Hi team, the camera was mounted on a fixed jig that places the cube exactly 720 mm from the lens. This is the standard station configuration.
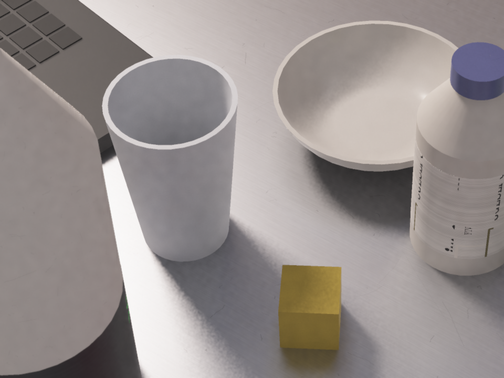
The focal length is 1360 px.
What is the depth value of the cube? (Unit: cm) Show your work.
Depth = 72.0 cm (given)
So the depth is 72.0 cm.
